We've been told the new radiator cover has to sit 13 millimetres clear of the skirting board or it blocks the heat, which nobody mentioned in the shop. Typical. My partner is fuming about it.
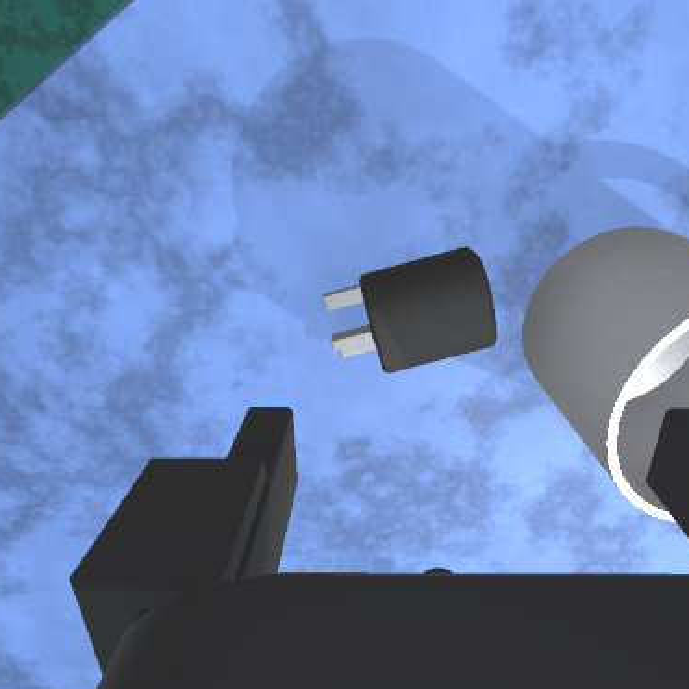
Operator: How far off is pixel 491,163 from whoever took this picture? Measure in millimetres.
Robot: 200 millimetres.
